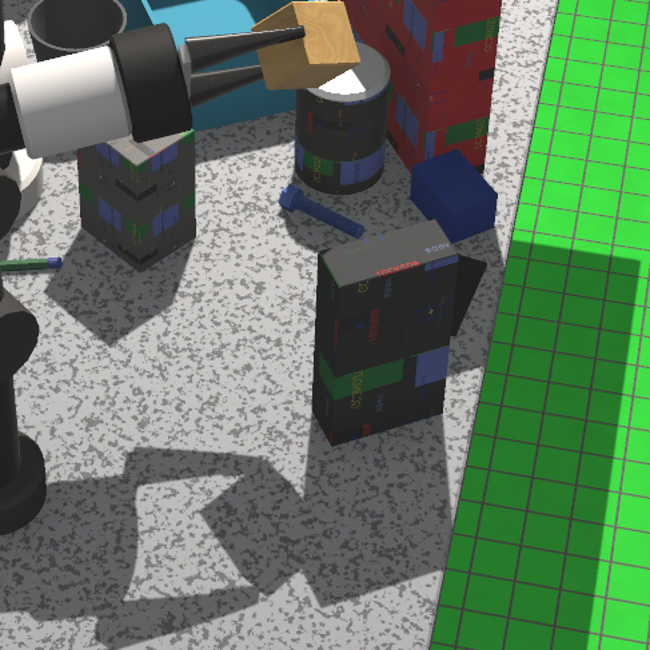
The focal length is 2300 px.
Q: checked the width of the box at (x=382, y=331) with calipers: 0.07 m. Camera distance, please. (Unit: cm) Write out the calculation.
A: Real span = 7.0 cm (given)
Opposite edges: (316, 330), (450, 335)
Apparent span = sqrt((450 - 316)^2 + (335 - 330)^2) = 134 px
Distance = focal length * real span / apparent span = 2300 * 7.0 / 134 = 120.1 cm
